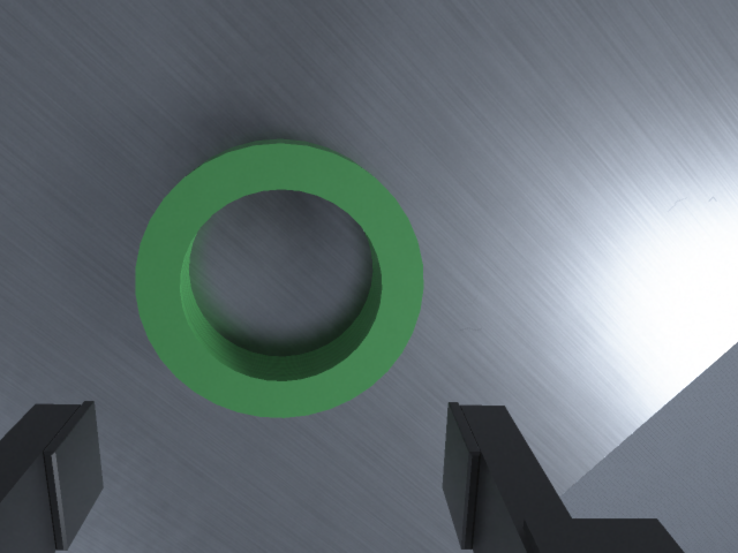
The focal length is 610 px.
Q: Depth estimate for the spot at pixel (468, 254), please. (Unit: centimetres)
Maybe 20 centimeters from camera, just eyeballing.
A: About 26 centimeters
